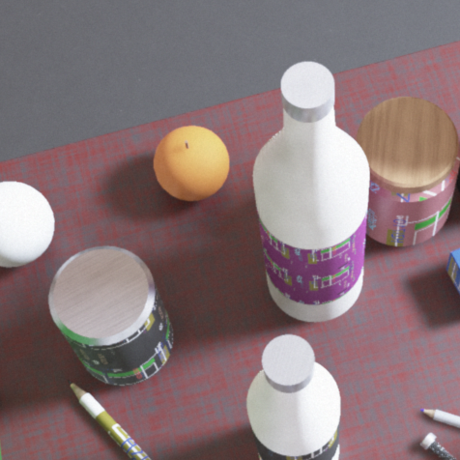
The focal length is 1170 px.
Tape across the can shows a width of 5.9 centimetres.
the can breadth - 5.9 centimetres
